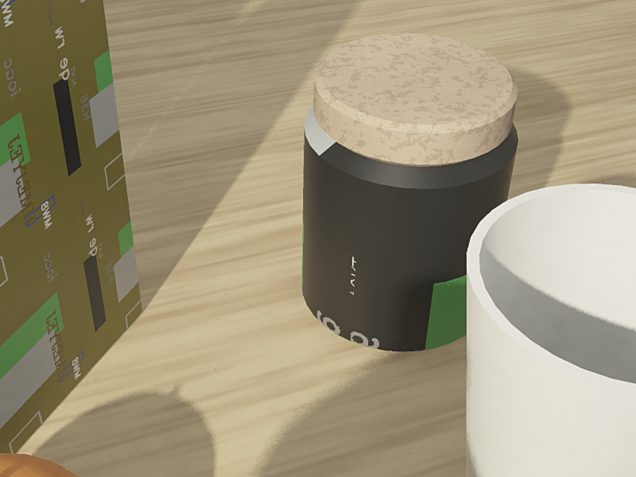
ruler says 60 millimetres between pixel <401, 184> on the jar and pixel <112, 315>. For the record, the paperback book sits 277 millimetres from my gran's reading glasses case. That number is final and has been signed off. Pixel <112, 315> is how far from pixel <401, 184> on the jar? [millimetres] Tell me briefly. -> 60 mm
